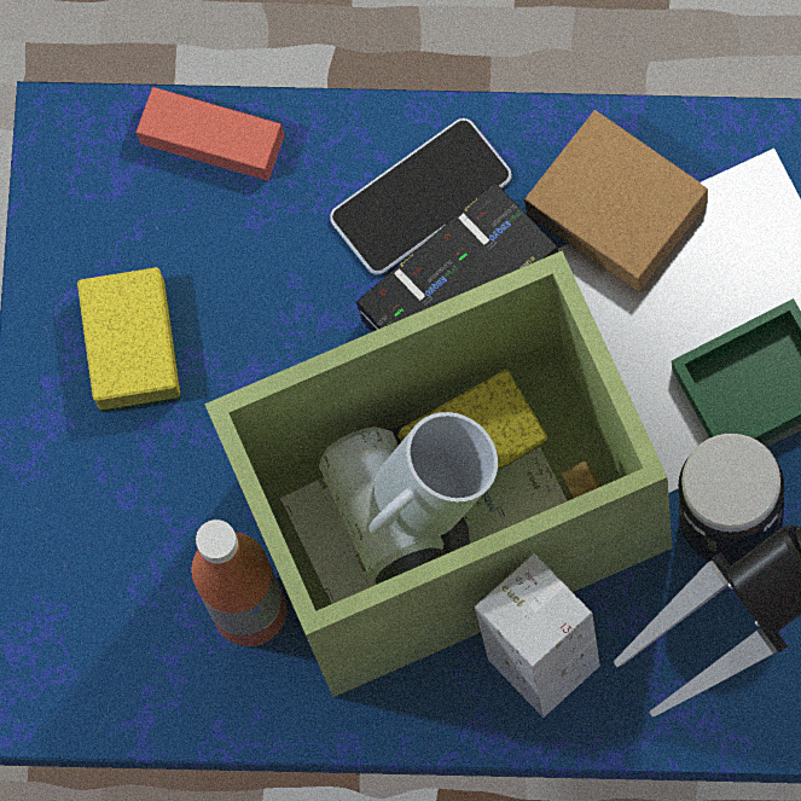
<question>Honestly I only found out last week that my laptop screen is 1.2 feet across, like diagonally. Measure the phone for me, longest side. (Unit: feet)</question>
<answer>About 0.5 feet.</answer>
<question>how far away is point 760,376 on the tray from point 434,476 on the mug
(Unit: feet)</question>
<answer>About 1 foot.</answer>
